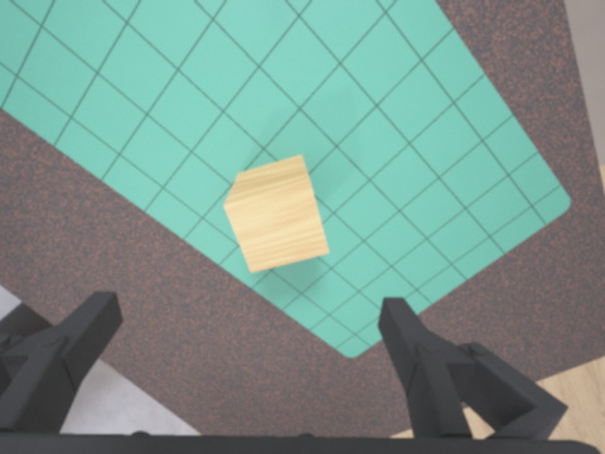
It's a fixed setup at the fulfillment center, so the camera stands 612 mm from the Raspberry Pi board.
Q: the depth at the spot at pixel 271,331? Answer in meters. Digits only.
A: 0.344
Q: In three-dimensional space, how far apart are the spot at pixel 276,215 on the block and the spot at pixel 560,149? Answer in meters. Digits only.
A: 0.26
